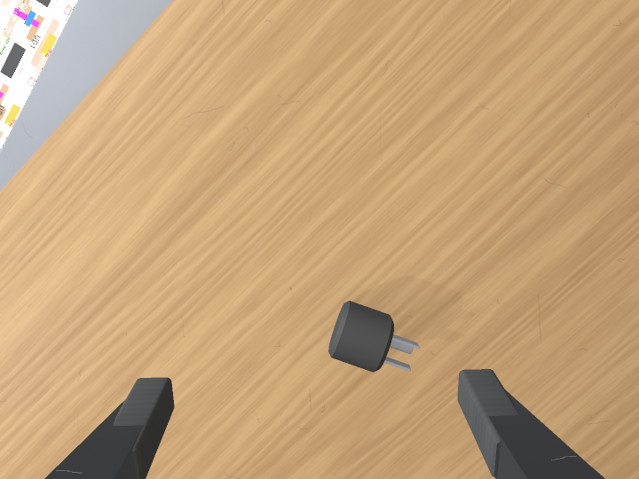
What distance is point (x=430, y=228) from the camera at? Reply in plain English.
The scene depth at point (x=430, y=228) is 29.9 cm.

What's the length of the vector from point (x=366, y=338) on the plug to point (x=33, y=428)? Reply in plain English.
The distance from point (x=366, y=338) on the plug to point (x=33, y=428) is 21.2 cm.

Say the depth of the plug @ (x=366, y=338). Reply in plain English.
The camera sees the plug @ (x=366, y=338) at a depth of 27.4 cm.

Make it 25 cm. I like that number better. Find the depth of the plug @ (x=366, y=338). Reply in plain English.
The plug @ (x=366, y=338) is at a depth of 27.4 cm.

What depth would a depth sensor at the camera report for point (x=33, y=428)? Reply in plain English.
Measured from the camera, point (x=33, y=428) is 32.9 cm away.

